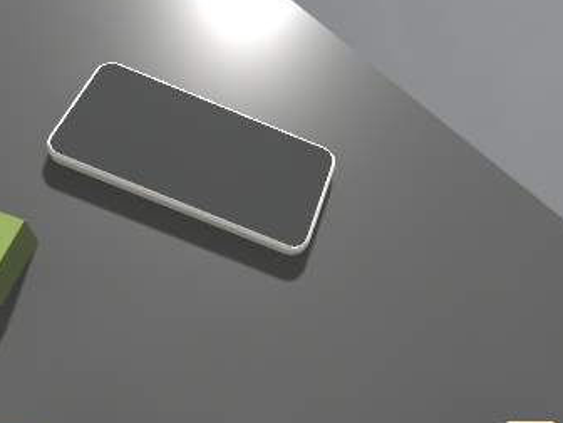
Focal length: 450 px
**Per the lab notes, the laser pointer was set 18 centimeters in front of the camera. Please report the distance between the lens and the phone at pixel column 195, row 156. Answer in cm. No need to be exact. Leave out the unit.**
24

